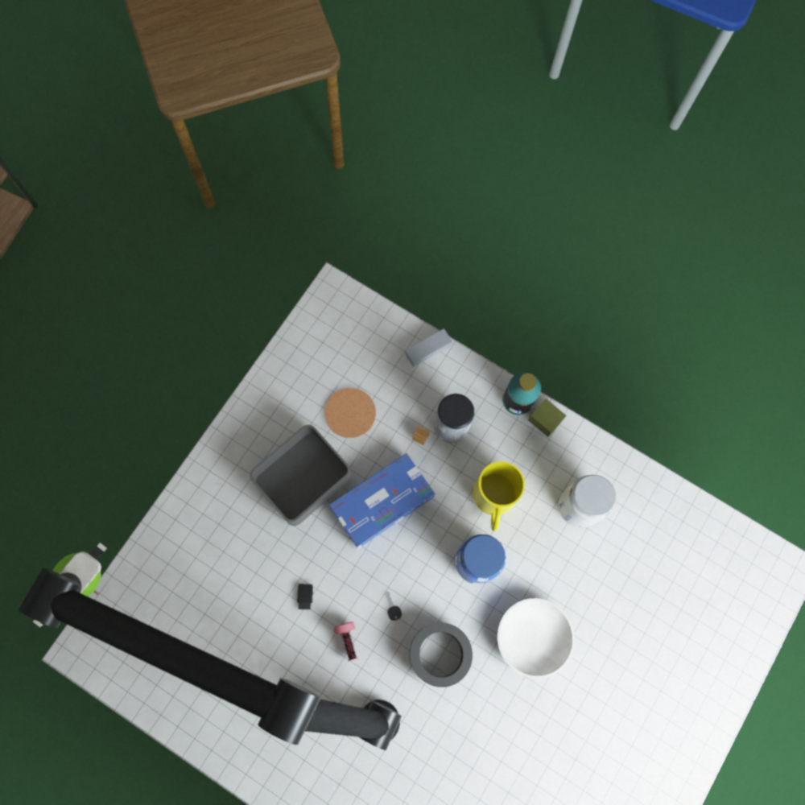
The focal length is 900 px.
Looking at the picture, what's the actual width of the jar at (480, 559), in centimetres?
8 cm
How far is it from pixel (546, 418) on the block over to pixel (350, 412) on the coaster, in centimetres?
37 cm
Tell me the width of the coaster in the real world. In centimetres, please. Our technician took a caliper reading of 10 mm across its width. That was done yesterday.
I think there's been a mix-up: it looks like 10 cm, not 10 mm.
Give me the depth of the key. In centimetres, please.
162 cm
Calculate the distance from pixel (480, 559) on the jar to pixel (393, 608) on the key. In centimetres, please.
21 cm
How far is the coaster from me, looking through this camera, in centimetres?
171 cm
